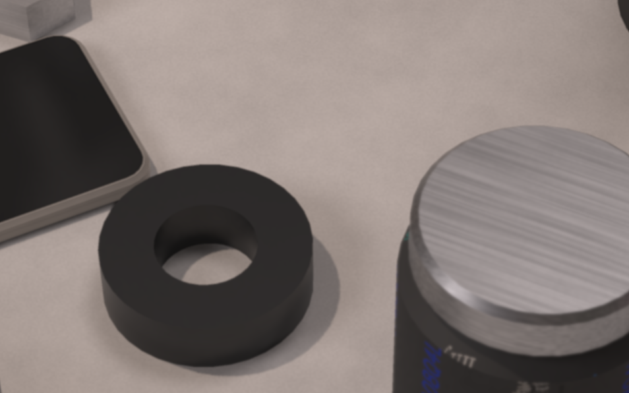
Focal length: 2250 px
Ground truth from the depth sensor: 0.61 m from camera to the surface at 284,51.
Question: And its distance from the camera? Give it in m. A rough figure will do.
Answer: 0.61 m

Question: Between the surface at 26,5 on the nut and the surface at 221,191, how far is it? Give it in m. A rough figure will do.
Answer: approx. 0.09 m

